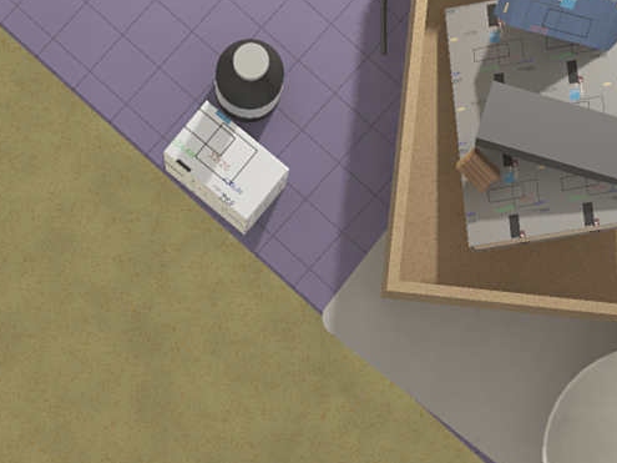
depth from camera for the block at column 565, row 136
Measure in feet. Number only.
11
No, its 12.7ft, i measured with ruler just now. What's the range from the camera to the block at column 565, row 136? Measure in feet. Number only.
12.7
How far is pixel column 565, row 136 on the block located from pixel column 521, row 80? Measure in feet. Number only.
0.3
